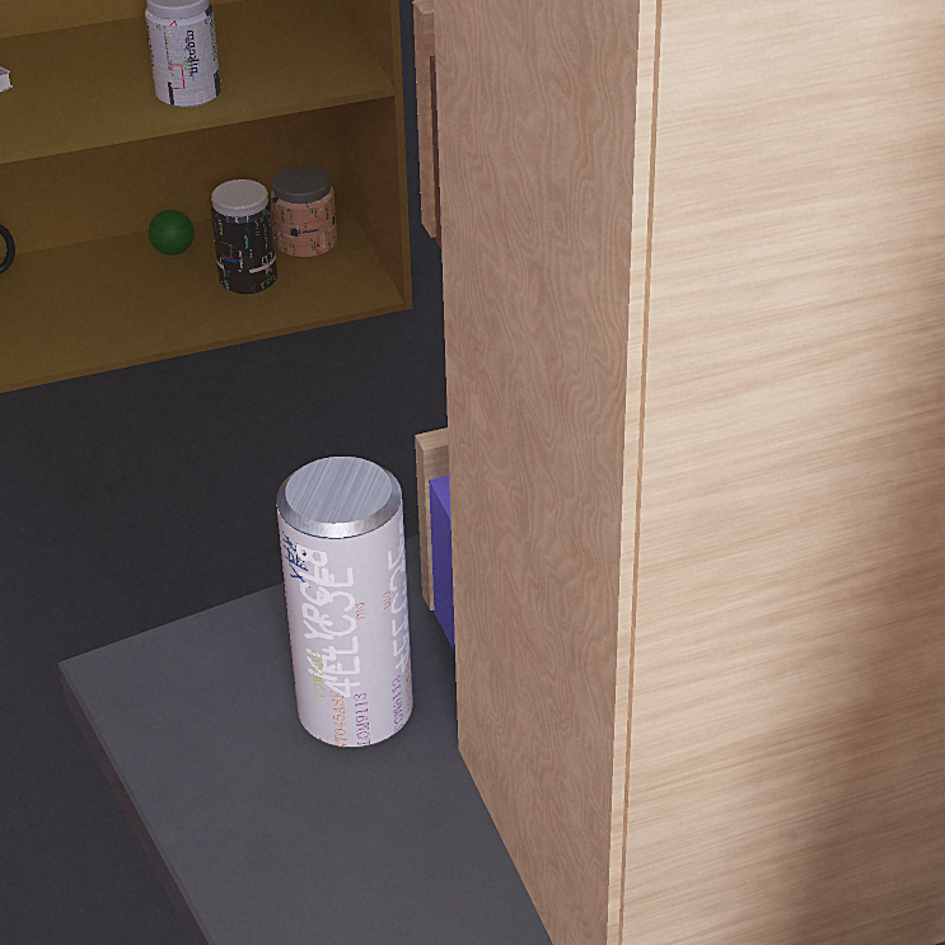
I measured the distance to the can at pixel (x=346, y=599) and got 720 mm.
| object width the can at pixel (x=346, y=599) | 43 mm. |
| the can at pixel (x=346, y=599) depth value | 720 mm. |
